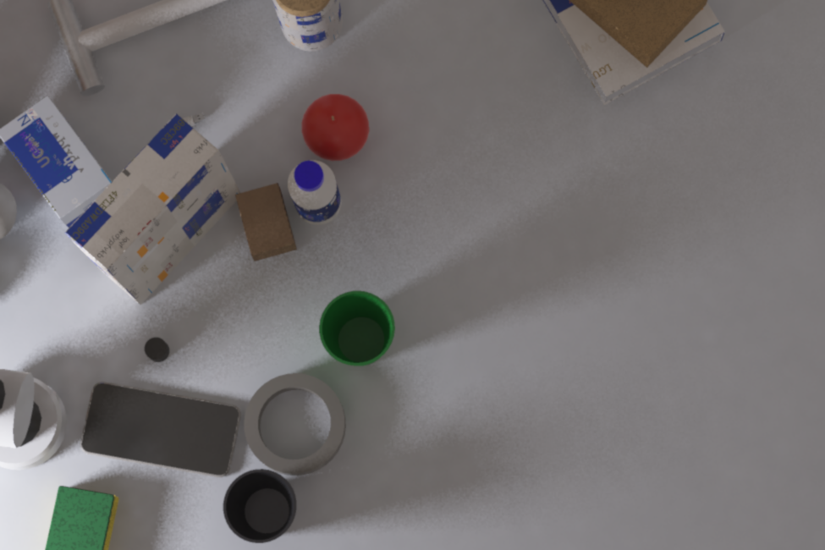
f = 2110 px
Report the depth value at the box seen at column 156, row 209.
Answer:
Approximately 2.07 m
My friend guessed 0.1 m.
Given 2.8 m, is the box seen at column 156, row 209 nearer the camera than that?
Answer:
Yes
